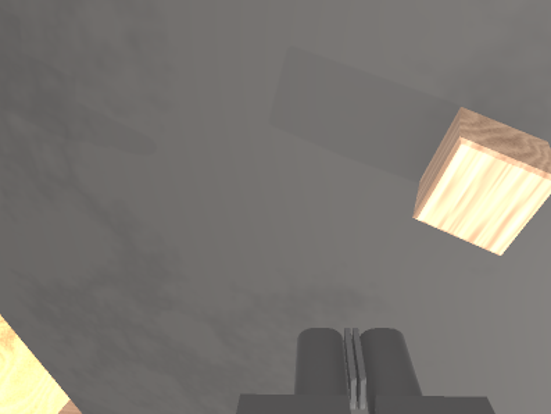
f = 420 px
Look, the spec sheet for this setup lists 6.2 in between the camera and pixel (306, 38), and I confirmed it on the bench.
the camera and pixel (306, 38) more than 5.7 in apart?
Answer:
Yes.
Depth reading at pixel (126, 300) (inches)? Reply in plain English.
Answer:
Pixel (126, 300) is at a depth of 11.1 in.
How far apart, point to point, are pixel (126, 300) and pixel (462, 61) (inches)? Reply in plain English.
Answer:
Pixel (126, 300) and pixel (462, 61) are 9.5 in apart.
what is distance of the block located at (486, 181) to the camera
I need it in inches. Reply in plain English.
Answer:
The distance from the camera to the block located at (486, 181) is 5 in.
